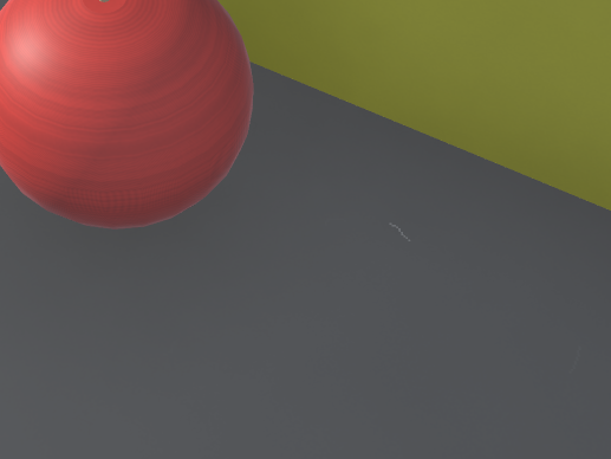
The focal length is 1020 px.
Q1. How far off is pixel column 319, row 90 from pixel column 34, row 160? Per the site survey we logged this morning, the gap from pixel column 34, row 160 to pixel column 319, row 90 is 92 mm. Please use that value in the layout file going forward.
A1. 92 mm

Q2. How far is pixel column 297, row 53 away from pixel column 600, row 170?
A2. 82 mm

